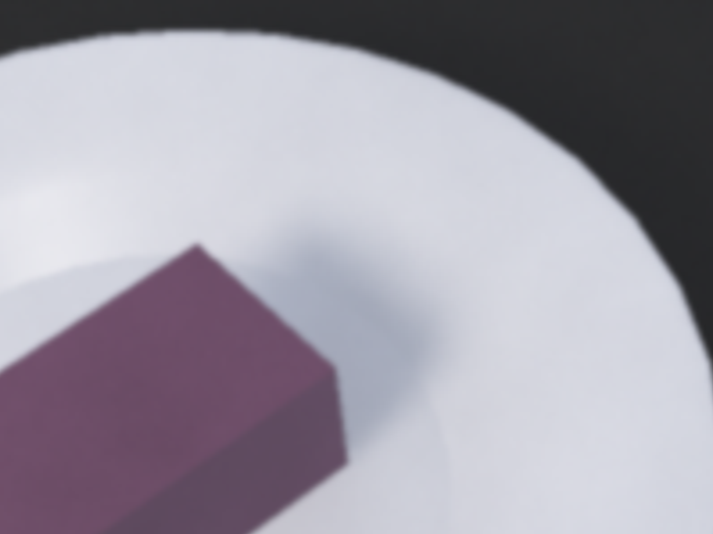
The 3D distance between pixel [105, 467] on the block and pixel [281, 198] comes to 7.8 cm.
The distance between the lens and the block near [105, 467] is 27.3 cm.
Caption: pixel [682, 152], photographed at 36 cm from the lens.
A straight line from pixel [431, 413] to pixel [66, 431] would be 6.5 cm long.
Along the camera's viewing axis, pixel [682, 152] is 36 cm out.
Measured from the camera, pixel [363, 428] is 31.7 cm away.
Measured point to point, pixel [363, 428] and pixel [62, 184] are 7.9 cm apart.
